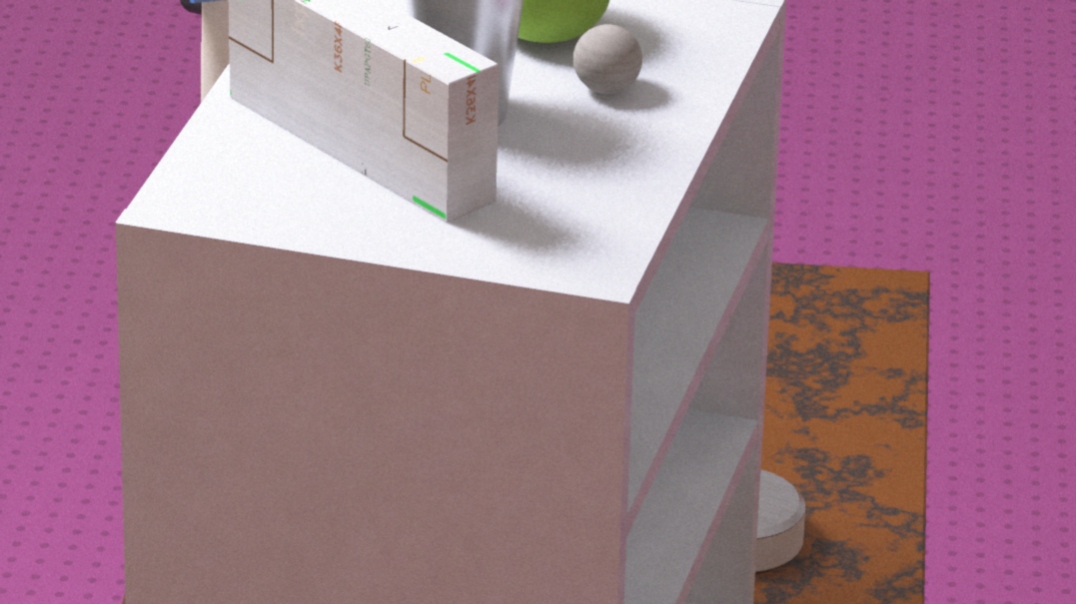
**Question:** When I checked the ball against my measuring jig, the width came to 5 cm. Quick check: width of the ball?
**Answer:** 5 cm

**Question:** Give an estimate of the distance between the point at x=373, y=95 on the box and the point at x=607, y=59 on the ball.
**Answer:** 21 cm

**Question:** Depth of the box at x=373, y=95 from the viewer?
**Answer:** 354 cm

